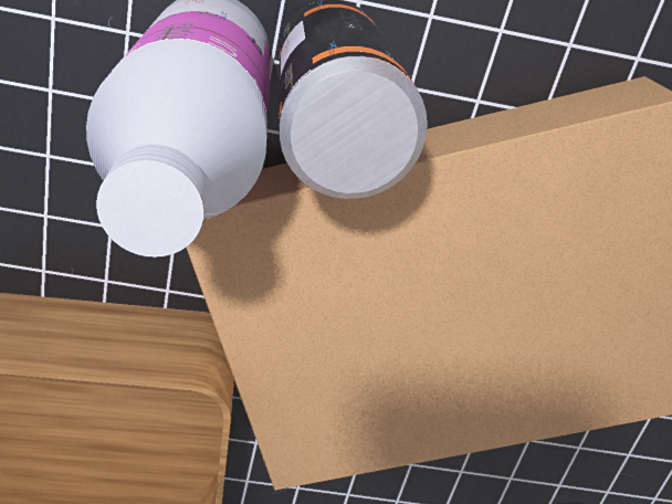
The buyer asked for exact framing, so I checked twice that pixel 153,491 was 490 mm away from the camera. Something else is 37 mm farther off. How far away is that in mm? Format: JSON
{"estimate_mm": 527}
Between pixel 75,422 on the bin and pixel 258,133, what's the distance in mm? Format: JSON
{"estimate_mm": 315}
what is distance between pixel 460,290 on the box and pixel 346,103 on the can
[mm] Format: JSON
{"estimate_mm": 177}
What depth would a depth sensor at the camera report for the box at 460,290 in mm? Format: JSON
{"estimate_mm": 389}
